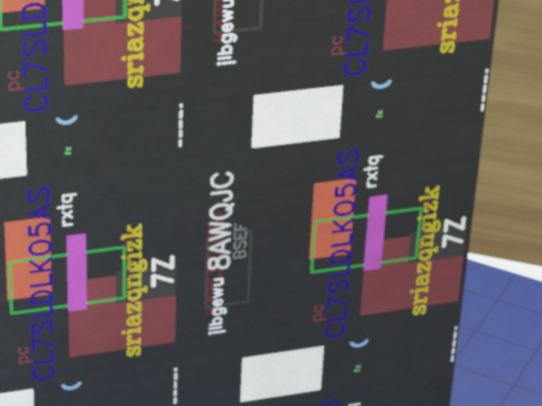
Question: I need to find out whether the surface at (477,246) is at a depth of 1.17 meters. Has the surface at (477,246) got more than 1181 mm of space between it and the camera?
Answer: No.

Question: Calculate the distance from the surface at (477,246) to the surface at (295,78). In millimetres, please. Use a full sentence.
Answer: Measured point to point, the surface at (477,246) and the surface at (295,78) are 587 mm apart.

